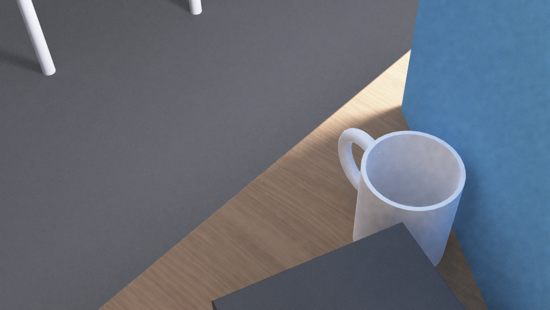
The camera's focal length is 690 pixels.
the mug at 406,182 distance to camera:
50 cm.
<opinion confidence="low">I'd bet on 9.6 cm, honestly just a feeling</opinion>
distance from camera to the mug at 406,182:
50 cm.
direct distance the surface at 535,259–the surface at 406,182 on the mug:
13.2 cm.
